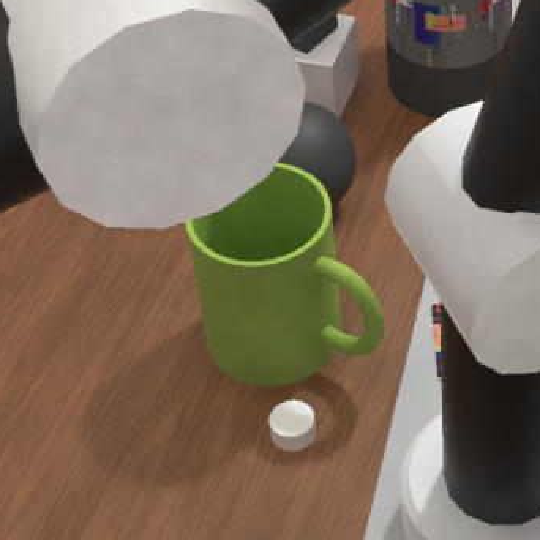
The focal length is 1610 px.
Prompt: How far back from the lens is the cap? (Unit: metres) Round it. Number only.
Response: 0.8

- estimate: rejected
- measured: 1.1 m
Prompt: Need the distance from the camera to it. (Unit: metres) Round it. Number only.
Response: 1.1

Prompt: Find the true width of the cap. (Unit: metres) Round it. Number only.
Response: 0.03

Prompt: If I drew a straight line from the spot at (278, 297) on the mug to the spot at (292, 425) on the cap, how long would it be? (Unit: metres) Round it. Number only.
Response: 0.09

